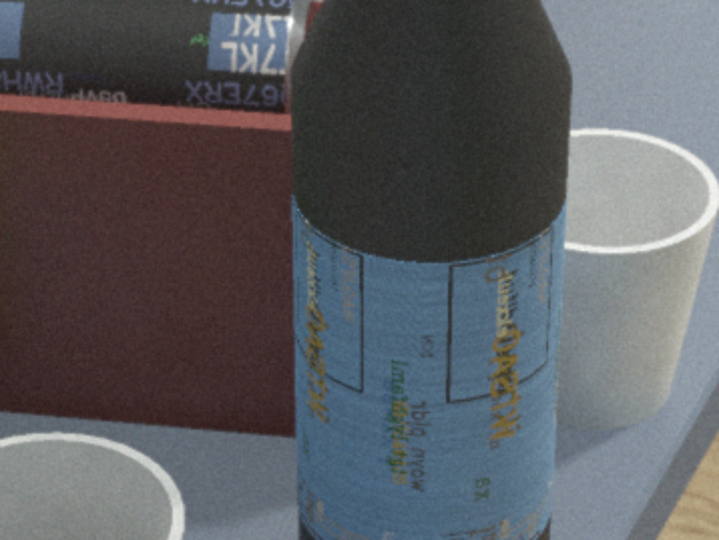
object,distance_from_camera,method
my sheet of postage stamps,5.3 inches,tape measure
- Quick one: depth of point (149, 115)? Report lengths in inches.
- Estimated at 32.6 inches.
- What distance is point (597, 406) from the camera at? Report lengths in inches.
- Maybe 34.9 inches.
